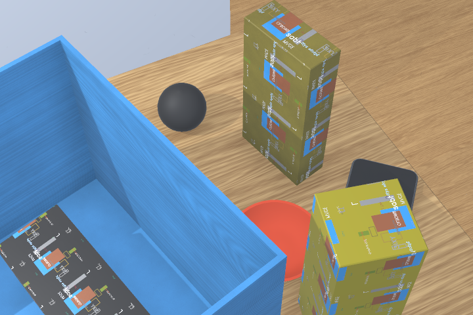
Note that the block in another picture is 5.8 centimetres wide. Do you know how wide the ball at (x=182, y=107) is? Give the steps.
Distance ≈ 85.0 cm
Opposite edges: (157, 107), (205, 107)
Span in the image = 205 − 157 = 48 px
Focal length ≈ 740 px
Real span = distance × span in the image ÷ focal length = 85.0 × 48 ÷ 740 = 5.5 cm
